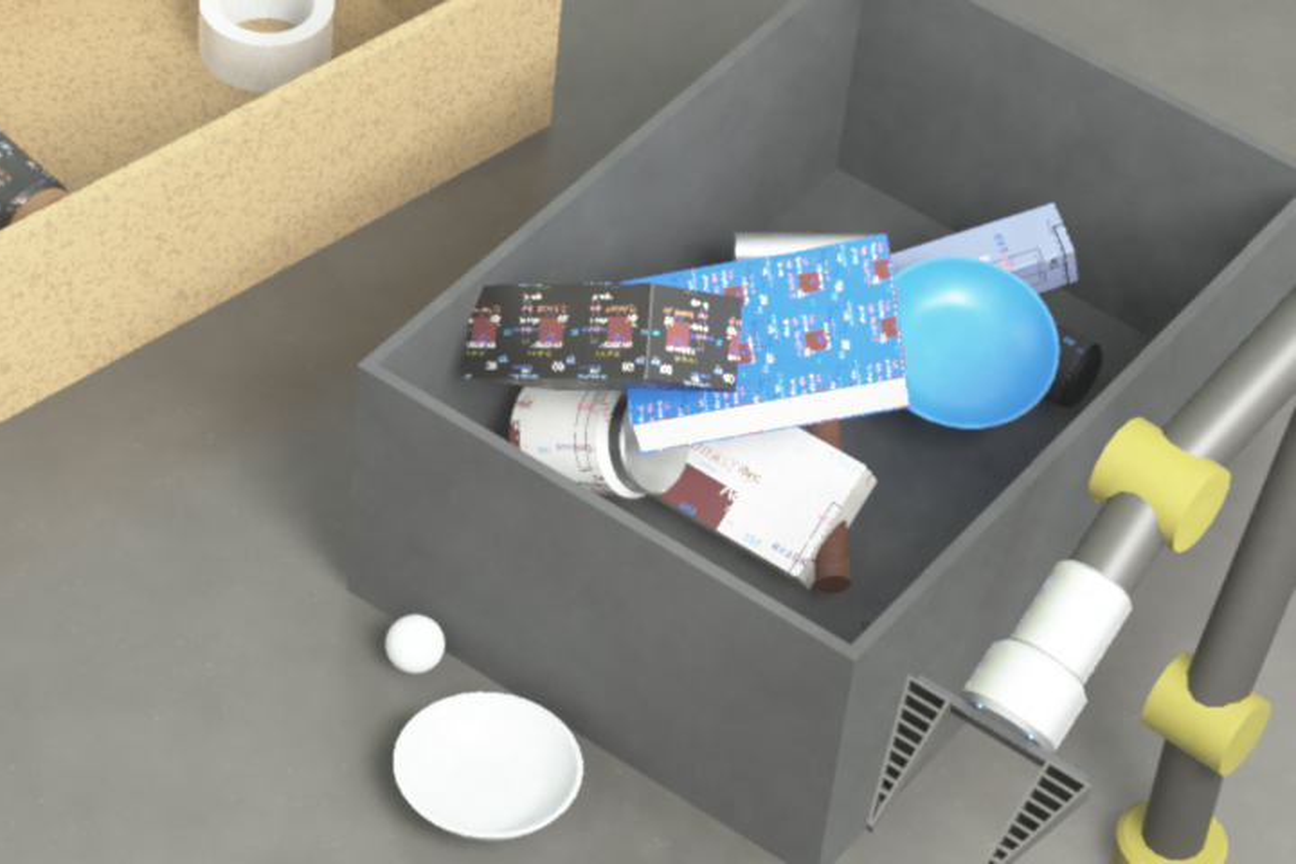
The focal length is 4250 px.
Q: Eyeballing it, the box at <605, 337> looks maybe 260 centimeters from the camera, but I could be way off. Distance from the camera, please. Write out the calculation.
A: Physical span ≈ 18.9 cm
Edge pixels: (467, 334), (739, 338)
Span in the image = √((739 - 467)² + (338 - 334)²) = 272 px
Depth = focal length · physical span / span in the image = 4250 · 18.9 / 272 = 295.3 cm
